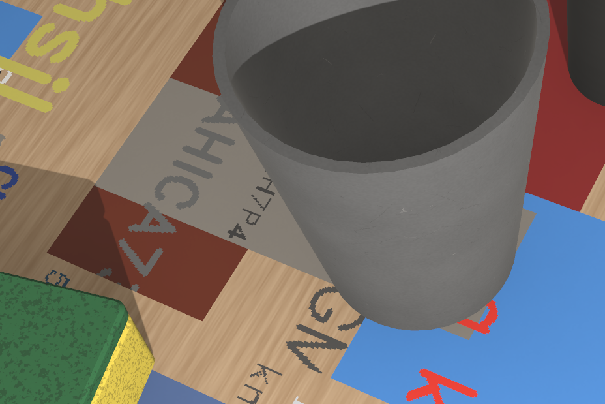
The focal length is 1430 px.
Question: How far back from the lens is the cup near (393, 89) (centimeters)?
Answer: Roughly 40.4 cm

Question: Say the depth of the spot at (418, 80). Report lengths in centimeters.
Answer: Roughly 40.1 cm

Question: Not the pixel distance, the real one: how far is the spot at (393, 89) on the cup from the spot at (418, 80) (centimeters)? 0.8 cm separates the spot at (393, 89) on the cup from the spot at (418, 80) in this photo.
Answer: 0.8 cm

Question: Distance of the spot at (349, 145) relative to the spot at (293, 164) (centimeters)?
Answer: Roughly 9.4 cm

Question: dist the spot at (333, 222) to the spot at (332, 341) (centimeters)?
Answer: Roughly 7.2 cm

